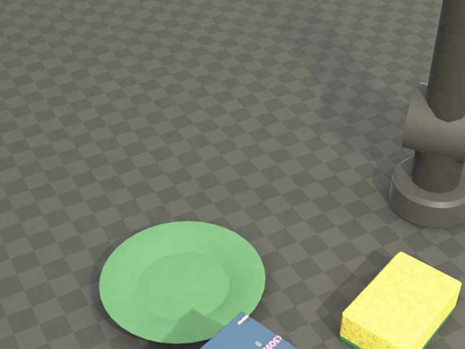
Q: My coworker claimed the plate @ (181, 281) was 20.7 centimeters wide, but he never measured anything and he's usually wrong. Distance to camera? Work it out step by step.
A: Actual size ~ 15.0 cm
Edge pixels: (100, 282), (264, 282)
Size in the image = 264 - 100 = 164 px
Focal length ~ 730 px
Depth = focal length * actual size / size in the image = 730 * 15.0 / 164 = 66.8 cm
